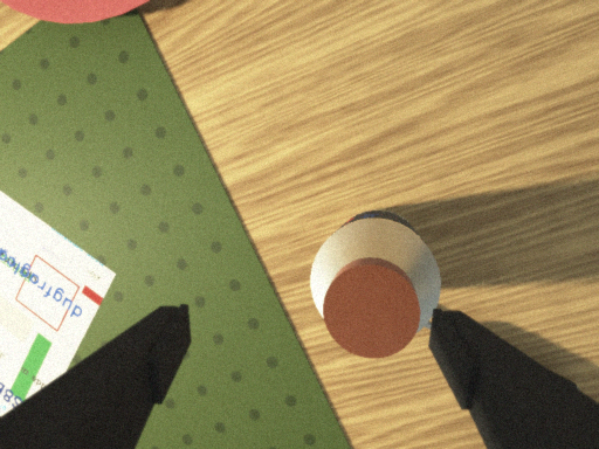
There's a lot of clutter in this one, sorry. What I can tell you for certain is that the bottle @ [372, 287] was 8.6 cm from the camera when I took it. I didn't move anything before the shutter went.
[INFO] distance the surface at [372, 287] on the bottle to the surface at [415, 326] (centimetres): 1.3
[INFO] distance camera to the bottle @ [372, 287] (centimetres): 8.6
